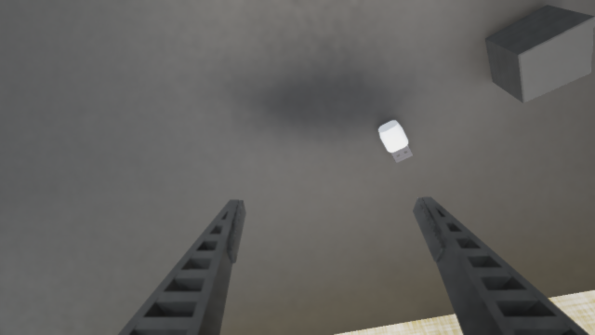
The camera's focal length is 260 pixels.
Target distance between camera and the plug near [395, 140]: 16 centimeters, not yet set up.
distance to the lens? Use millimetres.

169 mm

